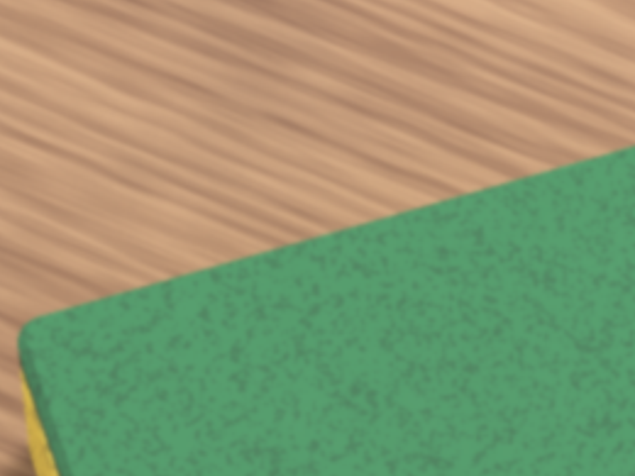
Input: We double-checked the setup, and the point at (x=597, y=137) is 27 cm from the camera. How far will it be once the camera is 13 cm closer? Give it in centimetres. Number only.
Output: 14
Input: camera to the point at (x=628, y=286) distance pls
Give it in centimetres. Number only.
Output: 22.1
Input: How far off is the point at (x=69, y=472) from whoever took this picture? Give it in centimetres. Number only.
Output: 20.3
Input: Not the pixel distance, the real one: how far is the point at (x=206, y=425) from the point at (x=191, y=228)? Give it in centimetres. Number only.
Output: 5.4
